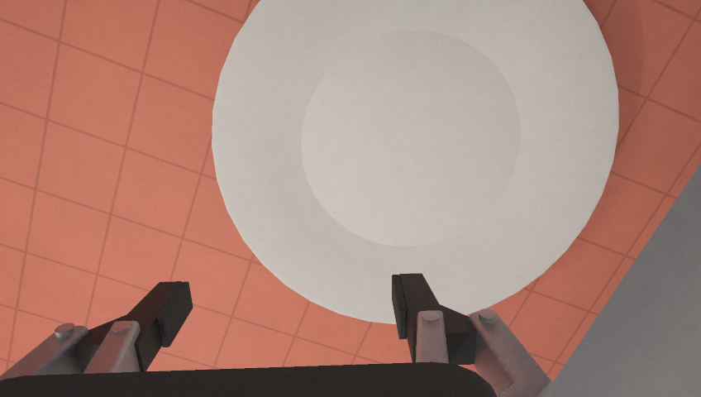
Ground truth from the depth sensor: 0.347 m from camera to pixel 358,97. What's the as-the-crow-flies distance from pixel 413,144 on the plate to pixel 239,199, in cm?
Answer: 14.9 centimetres
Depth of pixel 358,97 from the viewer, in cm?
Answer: The depth is 34.7 centimetres.
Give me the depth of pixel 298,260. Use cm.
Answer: The depth is 37.8 centimetres.
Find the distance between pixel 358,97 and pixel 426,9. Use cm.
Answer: 8 centimetres
